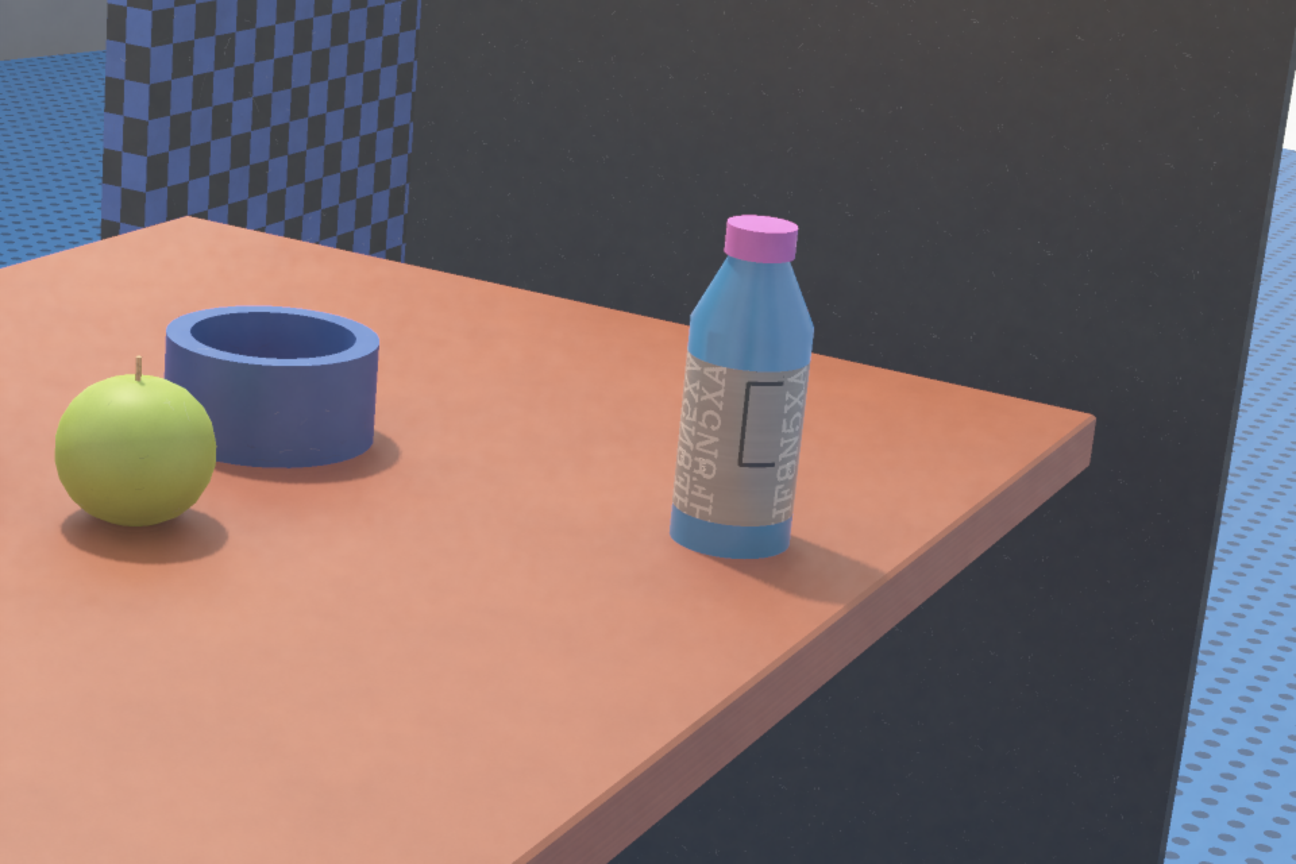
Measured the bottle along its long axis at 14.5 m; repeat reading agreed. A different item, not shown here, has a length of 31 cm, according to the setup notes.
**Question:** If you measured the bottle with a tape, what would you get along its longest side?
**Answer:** I think there's been a mix-up: it looks like 14.5 cm, not 14.5 m.

